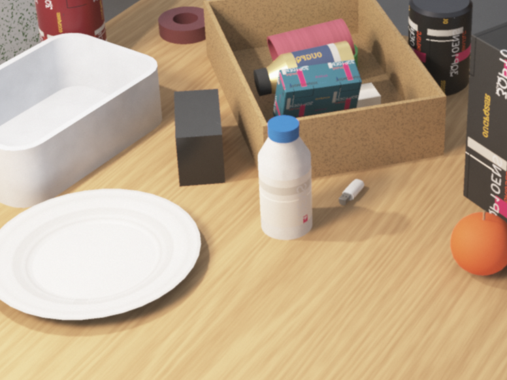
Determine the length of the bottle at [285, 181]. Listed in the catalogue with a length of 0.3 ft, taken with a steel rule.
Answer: That's given as 0.3 ft.
